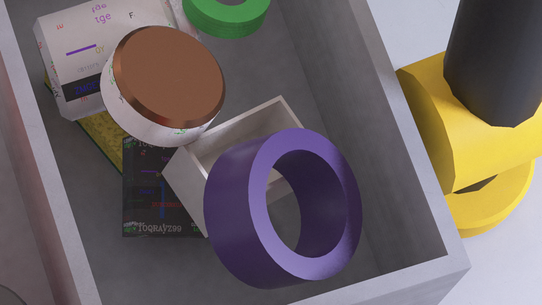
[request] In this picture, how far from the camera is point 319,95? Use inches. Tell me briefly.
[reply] 51.3 in from the camera.
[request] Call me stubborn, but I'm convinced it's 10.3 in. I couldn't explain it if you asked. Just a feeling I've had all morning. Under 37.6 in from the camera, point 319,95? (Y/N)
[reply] N.
